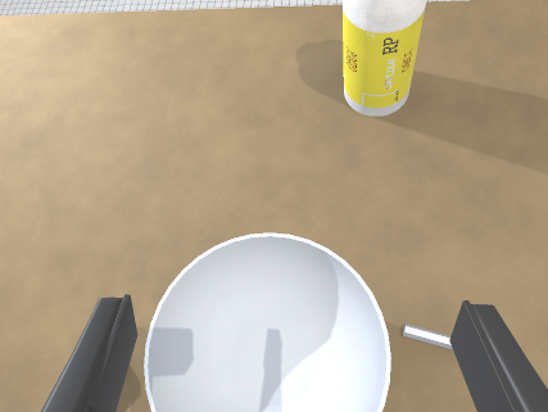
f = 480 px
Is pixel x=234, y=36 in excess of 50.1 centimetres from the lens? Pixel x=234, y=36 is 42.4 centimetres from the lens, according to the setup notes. no
